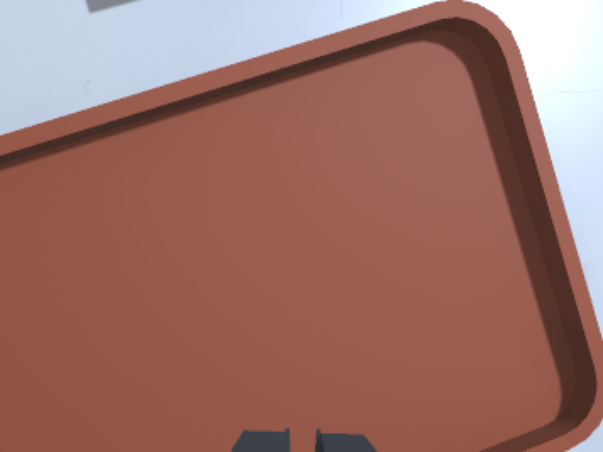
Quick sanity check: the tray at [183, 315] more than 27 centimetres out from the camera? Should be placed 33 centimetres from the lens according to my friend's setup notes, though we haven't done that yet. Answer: no
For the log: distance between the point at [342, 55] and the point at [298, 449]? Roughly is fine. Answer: approximately 13 centimetres
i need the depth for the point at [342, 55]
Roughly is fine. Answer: approximately 21 centimetres
